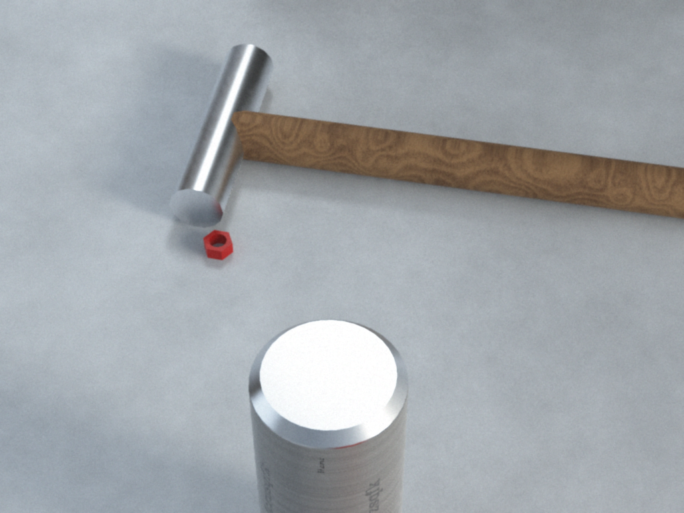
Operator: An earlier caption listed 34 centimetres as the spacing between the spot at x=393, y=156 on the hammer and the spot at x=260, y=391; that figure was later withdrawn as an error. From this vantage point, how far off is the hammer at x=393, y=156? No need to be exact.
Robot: 69 centimetres
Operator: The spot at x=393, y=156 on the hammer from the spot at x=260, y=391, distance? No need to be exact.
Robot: 26 centimetres
